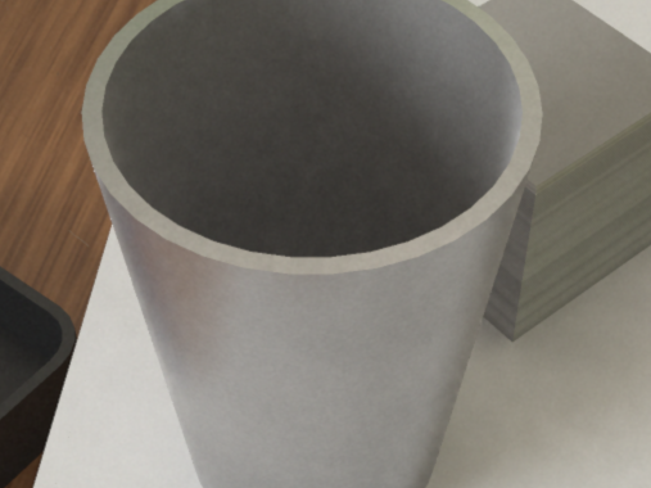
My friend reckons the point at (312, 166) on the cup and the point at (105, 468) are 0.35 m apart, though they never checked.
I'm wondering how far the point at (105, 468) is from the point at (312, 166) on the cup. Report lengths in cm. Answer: 7.2
